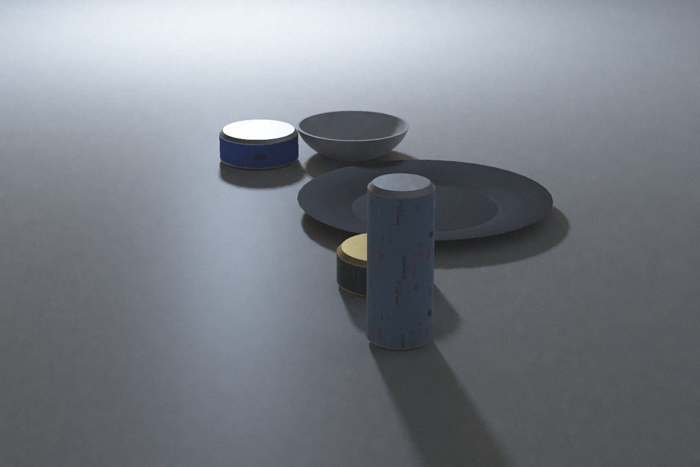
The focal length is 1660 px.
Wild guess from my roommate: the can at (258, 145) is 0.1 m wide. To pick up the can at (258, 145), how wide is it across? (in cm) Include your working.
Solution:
Depth ≈ 177.1 cm
Endpoints: (220, 145), (298, 145)
Apparent size = 298 − 220 = 78 px
Actual size = depth × apparent size ÷ focal length = 177.1 × 78 ÷ 1660 = 8.3 cm
